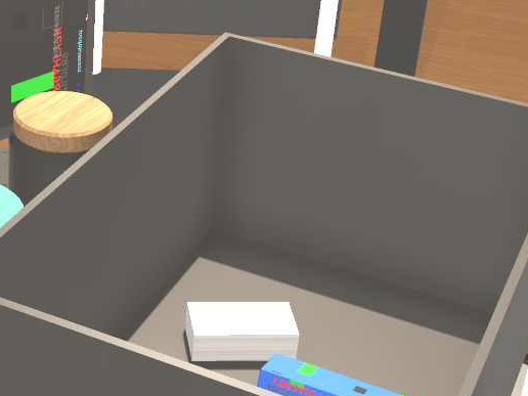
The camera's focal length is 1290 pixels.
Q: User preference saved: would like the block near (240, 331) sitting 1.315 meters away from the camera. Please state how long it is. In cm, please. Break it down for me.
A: Distance ≈ 87.3 cm
Edges: (186, 331), (297, 331)
Apparent size = 297 - 186 = 111 px
Actual size = distance · apparent size / focal length = 87.3 · 111 / 1290 = 7.5 cm
